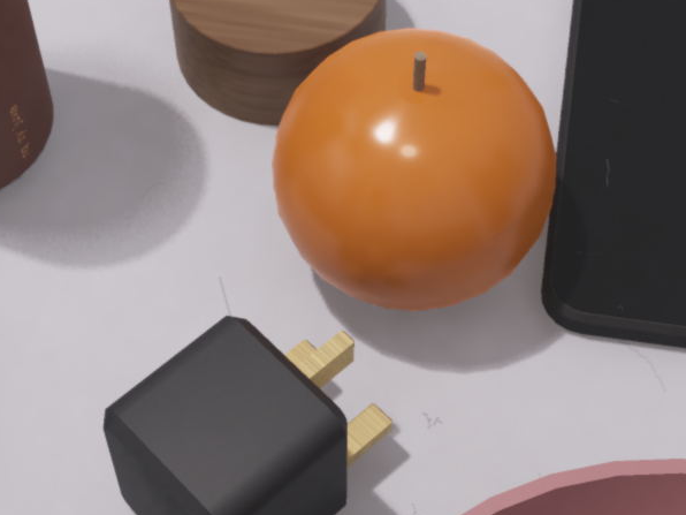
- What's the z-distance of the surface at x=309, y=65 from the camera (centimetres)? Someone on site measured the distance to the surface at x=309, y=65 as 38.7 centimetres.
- 38.7 centimetres
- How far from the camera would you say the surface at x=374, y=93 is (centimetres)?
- 33.7 centimetres
